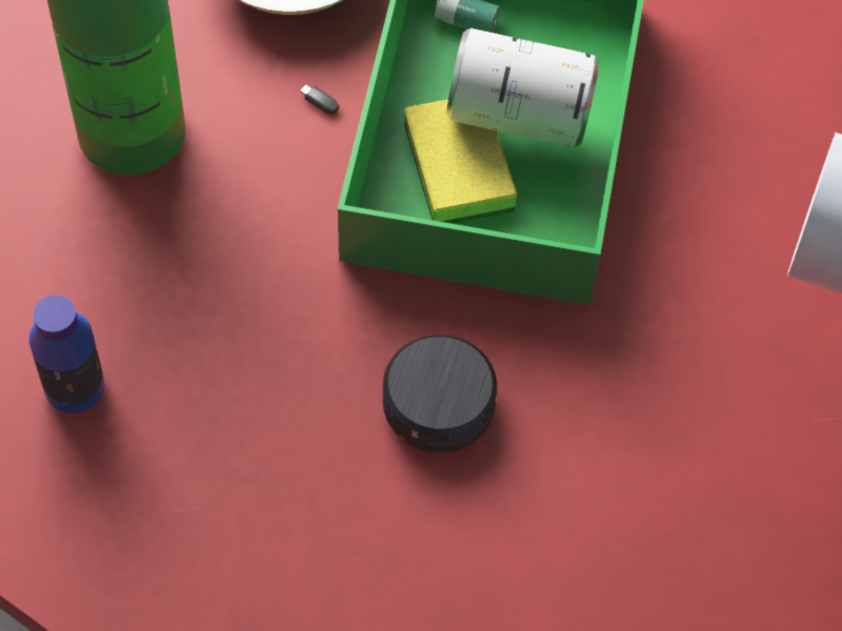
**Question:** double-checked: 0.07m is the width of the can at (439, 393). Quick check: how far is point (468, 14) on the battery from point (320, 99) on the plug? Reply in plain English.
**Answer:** Straight-line distance, point (468, 14) on the battery to point (320, 99) on the plug: 0.12m.

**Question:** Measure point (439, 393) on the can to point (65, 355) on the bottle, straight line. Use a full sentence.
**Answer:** From point (439, 393) on the can to point (65, 355) on the bottle it is 0.23m.

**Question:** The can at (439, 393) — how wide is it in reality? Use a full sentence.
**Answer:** The width across the can at (439, 393) works out to 0.07m.

